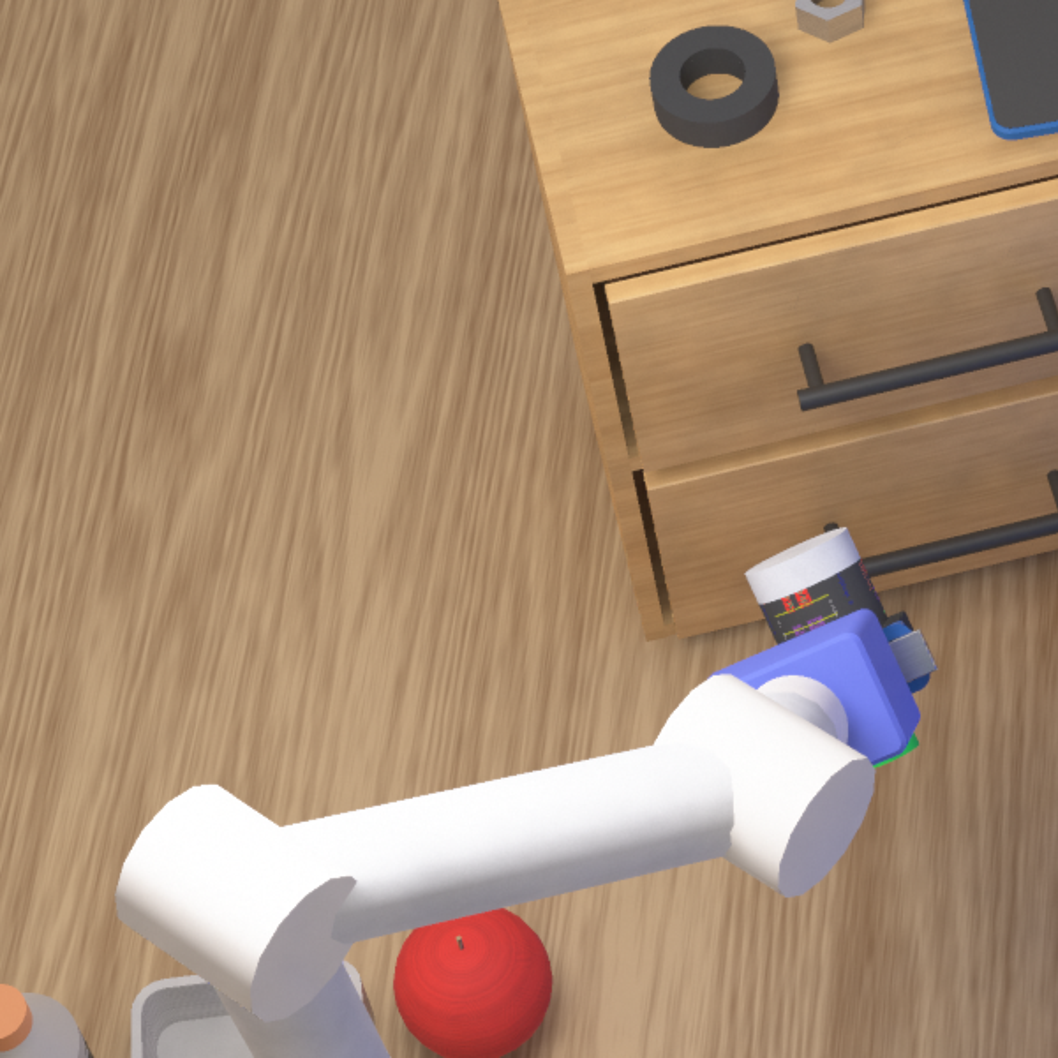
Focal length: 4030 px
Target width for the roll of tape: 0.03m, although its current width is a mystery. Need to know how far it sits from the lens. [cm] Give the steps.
Physical size ≈ 6.0 cm
Opposite edges: (653, 95), (777, 77)
Apparent size = sqrt((777 - 653)^2 + (95 - 77)^2) = 125 px
Depth = focal length * physical size / apparent size = 4030 * 6.0 / 125 = 193.4 cm
